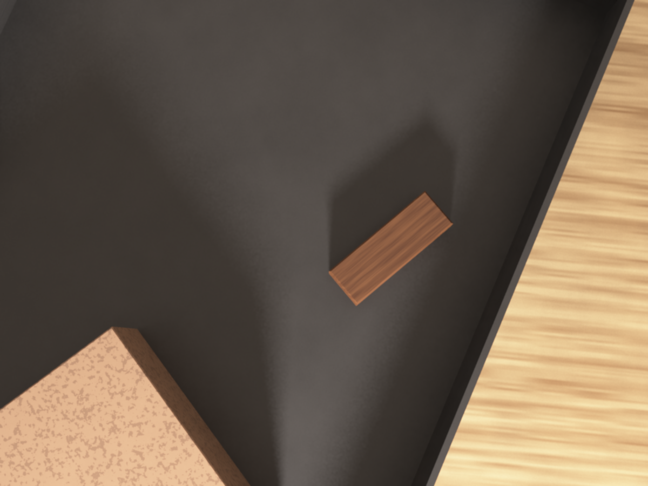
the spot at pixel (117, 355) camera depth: 63 centimeters
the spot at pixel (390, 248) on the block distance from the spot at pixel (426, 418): 12 centimeters
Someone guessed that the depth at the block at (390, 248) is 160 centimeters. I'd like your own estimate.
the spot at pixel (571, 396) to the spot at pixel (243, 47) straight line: 33 centimeters
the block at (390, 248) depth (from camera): 69 centimeters
